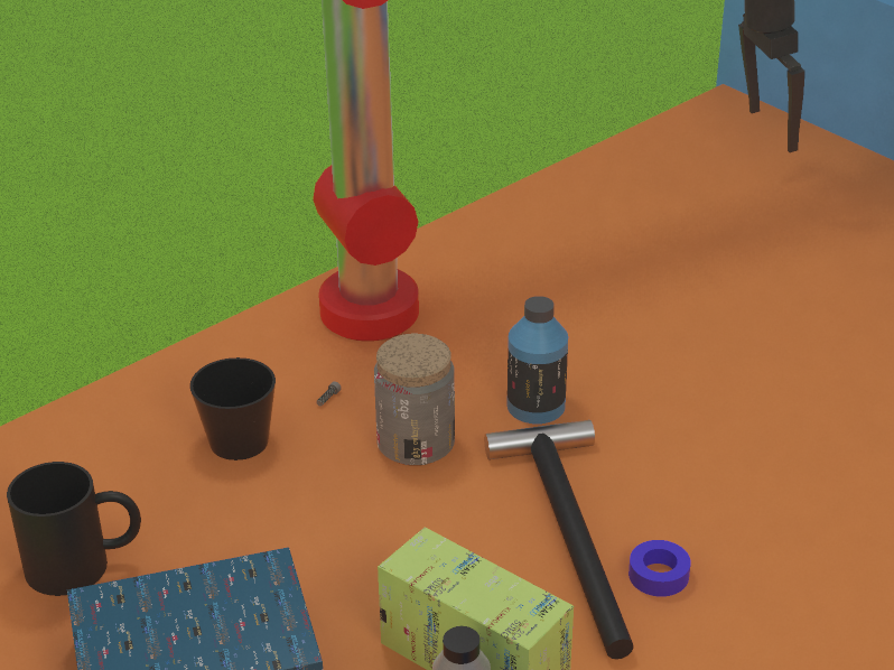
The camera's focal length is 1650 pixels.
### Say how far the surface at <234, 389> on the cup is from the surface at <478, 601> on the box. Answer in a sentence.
Taking depth into account, the surface at <234, 389> on the cup and the surface at <478, 601> on the box are 0.44 m apart.

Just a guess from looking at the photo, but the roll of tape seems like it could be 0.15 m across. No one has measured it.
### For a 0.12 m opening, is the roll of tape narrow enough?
Yes.

